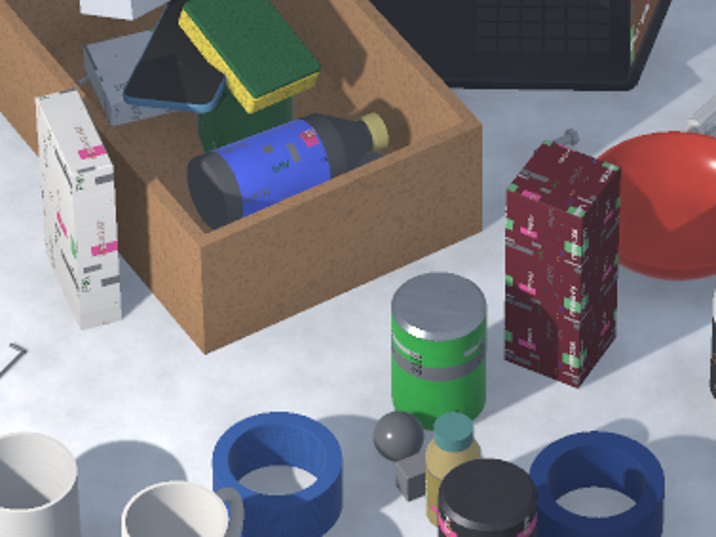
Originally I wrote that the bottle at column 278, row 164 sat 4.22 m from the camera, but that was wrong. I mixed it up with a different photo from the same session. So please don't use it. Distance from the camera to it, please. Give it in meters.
About 4.7 m
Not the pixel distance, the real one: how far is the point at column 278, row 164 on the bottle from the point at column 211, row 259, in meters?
About 0.13 m
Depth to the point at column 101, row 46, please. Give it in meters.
About 4.88 m
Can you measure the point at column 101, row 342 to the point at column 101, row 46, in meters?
About 0.31 m
